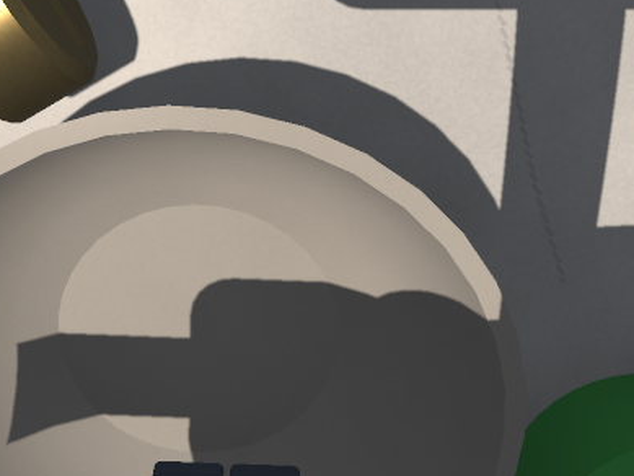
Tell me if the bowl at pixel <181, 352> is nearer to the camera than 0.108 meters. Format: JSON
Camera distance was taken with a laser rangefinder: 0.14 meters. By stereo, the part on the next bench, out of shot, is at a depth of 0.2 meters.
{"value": false}
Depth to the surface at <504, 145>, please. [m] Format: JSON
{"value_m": 0.134}
